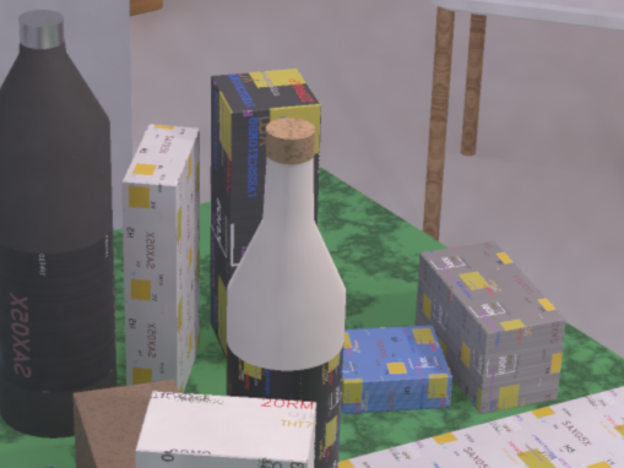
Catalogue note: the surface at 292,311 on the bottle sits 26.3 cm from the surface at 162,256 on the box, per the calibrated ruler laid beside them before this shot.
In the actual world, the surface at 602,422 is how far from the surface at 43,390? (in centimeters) 54
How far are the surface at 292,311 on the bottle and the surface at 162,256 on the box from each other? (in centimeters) 26.3
